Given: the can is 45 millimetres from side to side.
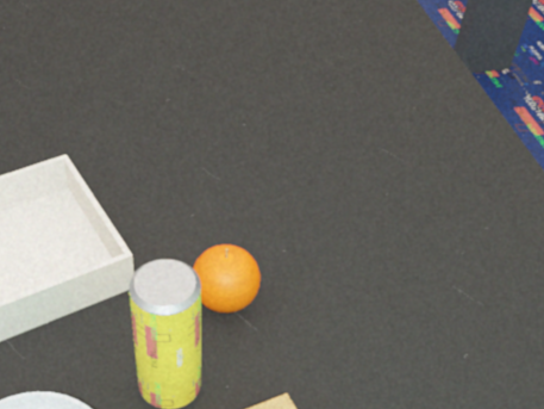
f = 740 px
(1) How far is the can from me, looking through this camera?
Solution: Approx. 479 millimetres.
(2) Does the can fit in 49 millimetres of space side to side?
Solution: Yes.
